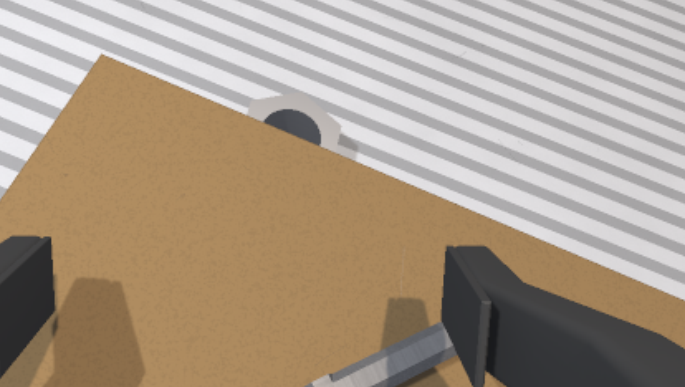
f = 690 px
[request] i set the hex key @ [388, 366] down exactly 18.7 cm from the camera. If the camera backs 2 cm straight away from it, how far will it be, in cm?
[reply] 20.7
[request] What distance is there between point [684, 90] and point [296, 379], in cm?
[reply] 27.8
